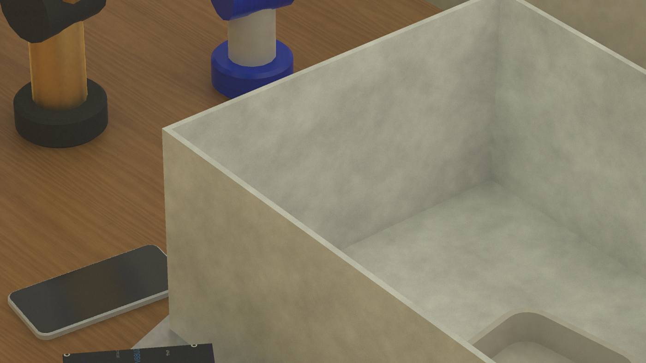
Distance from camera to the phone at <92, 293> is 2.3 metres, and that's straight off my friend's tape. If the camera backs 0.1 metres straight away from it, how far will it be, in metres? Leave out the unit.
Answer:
2.4
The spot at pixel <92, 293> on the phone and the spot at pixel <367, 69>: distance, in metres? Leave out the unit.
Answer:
0.34
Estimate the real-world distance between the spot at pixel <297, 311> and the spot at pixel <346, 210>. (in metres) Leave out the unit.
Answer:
0.29
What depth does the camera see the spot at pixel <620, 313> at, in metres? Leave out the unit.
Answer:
2.28
